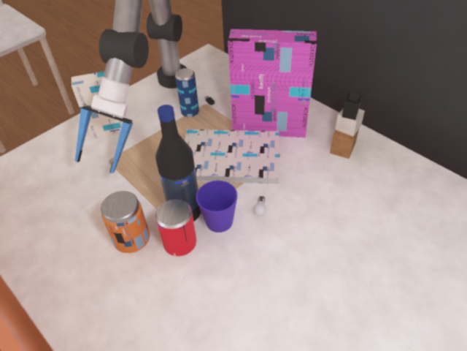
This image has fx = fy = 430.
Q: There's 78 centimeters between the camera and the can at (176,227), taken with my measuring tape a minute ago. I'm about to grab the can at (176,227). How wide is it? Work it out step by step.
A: Depth = 78.0 cm, as given
Opposite edges: (159, 231), (194, 224)
Size in the image = sqrt((194 - 159)^2 + (231 - 224)^2) = 36 px
True size = depth * size in the image / focal length = 78.0 * 36 / 430 = 6.5 cm
